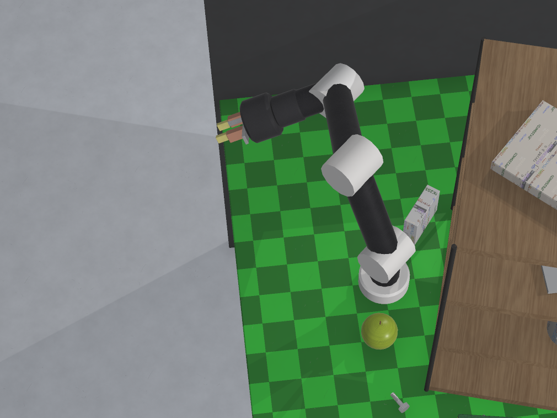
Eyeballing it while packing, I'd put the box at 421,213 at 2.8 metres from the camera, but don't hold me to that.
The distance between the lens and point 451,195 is 2.63 metres.
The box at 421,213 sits 2.53 metres from the camera.
